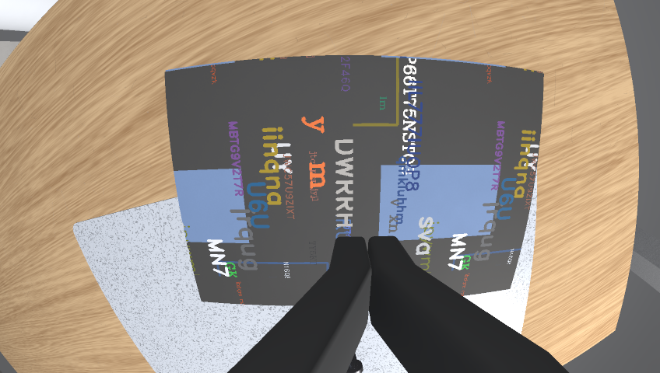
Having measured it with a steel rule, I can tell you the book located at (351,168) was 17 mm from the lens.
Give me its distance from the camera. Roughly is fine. 17 mm can't be right. It looks like about 17 centimetres.
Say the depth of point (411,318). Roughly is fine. Close to 7 centimetres.
